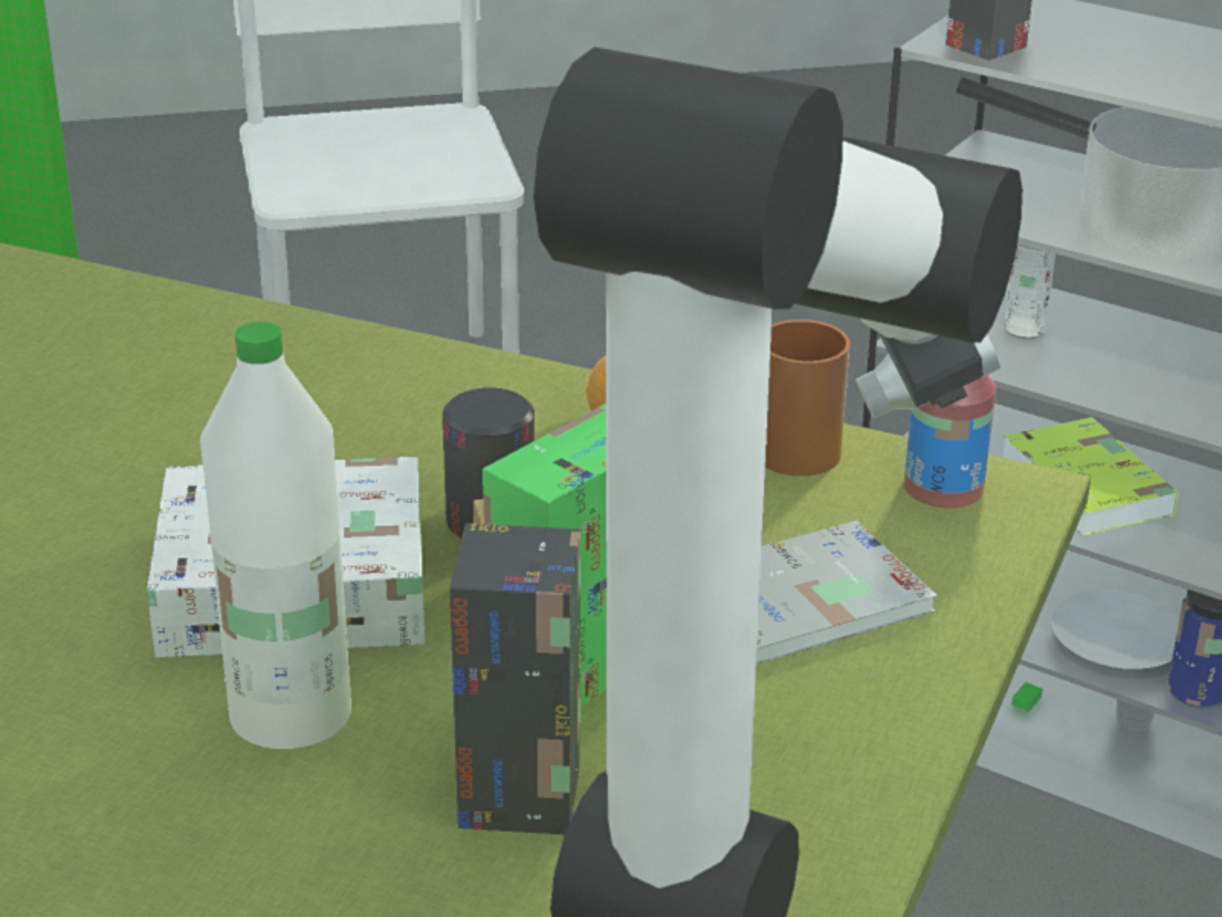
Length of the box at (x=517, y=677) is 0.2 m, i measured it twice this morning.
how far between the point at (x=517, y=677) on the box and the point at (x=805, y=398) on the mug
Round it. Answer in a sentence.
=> From the point at (x=517, y=677) on the box to the point at (x=805, y=398) on the mug it is 0.5 m.
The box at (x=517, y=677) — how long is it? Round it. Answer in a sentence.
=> The true length of the box at (x=517, y=677), not its pixel size, is 0.2 m.
